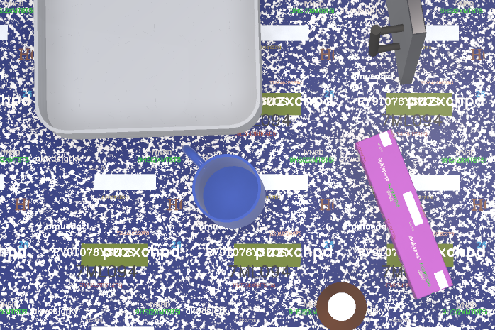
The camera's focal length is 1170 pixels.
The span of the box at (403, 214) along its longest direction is 0.19 meters.
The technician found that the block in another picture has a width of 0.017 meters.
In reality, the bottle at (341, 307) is 0.05 meters wide.
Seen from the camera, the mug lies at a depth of 1.39 meters.
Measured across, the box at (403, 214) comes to 0.05 meters.
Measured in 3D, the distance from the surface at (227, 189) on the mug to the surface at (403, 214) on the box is 0.21 meters.
